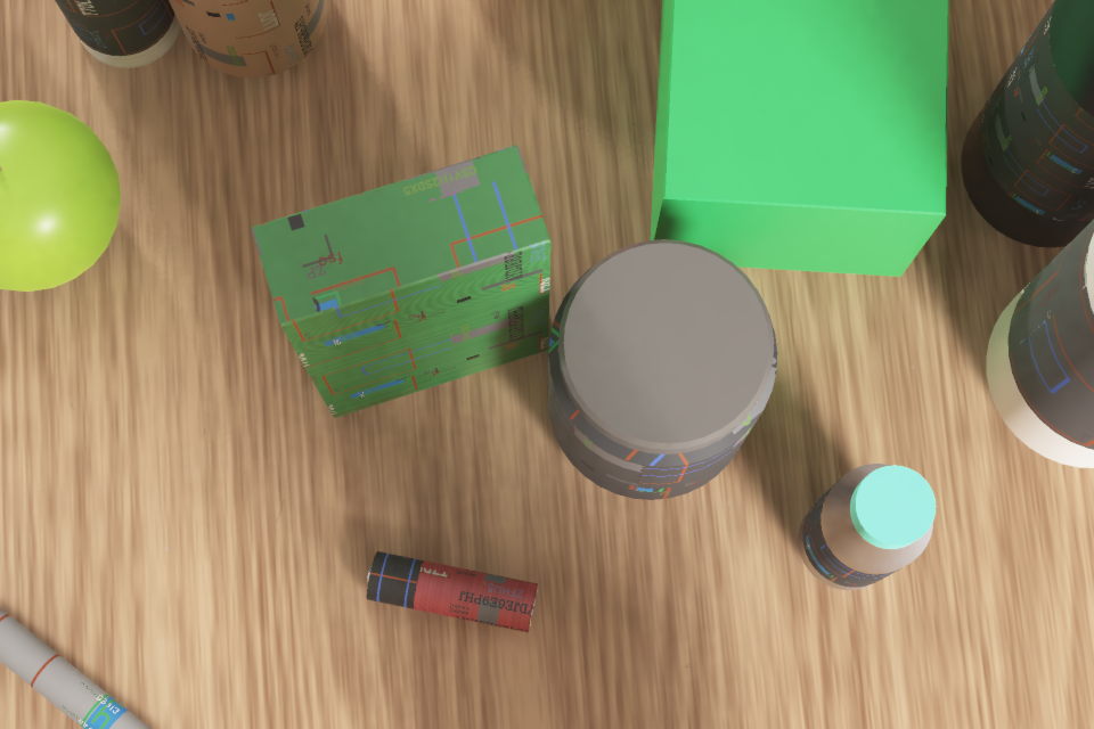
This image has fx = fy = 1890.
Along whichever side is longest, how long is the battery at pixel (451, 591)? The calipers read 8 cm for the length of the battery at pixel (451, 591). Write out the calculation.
Real size ≈ 8.0 cm (given)
So the length is 8.0 cm.
